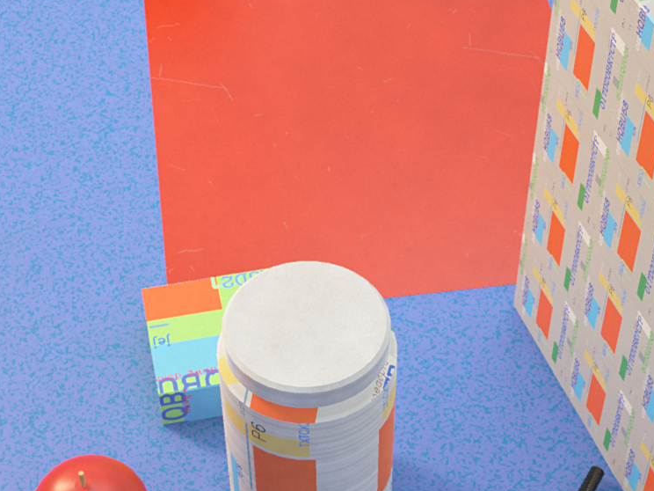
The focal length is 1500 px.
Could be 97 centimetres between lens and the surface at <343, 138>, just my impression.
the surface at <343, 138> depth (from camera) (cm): 96.4
